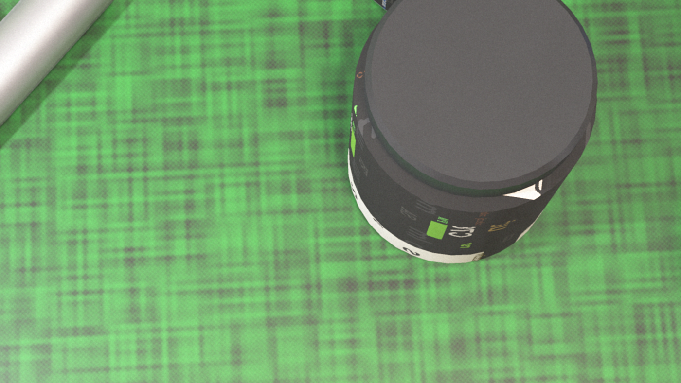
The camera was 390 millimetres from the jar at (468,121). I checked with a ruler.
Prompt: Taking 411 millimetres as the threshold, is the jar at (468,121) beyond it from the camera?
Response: no

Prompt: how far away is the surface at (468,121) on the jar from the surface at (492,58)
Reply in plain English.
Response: Straight-line distance, the surface at (468,121) on the jar to the surface at (492,58): 20 millimetres.

